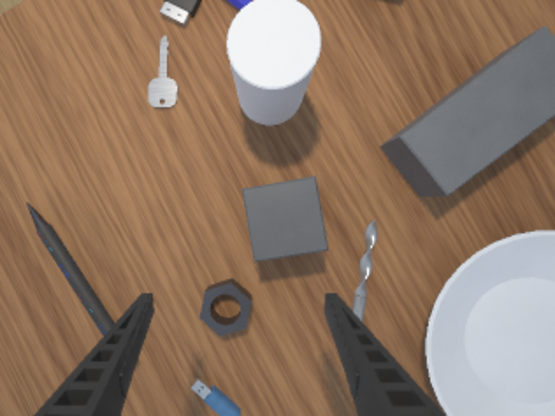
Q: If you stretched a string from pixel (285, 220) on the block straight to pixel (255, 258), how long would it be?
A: ~2.9 cm
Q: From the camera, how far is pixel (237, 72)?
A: ~17.8 cm
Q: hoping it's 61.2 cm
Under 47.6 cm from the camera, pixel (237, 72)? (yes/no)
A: Yes
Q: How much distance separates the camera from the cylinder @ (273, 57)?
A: ~17.8 cm
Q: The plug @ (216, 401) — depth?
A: ~25.4 cm
